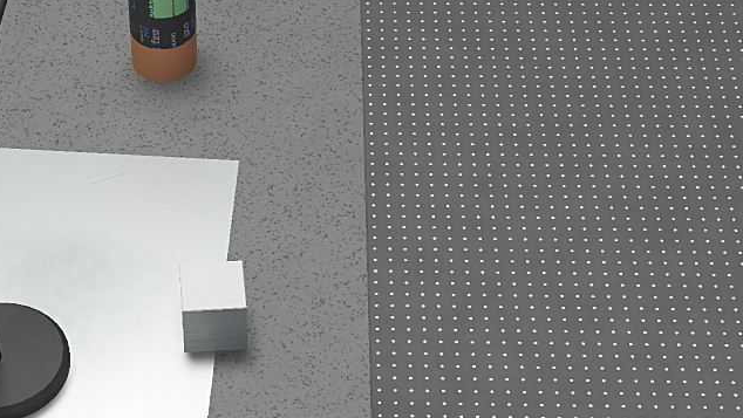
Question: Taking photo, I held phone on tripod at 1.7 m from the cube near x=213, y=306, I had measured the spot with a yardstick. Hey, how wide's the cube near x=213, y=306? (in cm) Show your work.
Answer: Distance from the camera = 170.0 cm (as stated)
Opposite edges: (182, 308), (245, 304)
Span in the image = sqrt((245 - 182)^2 + (308 - 304)^2) = 63 px
Focal length ≈ 2200 px
Real span = distance from the camera * span in the image / focal length = 170.0 * 63 / 2200 = 4.9 cm
